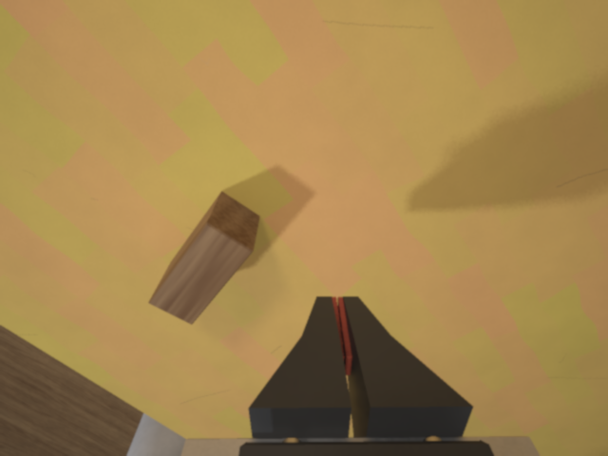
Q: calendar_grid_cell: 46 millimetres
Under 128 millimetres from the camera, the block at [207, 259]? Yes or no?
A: No.
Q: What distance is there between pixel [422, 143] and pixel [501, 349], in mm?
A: 166 millimetres.
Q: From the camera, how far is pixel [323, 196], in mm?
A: 186 millimetres.
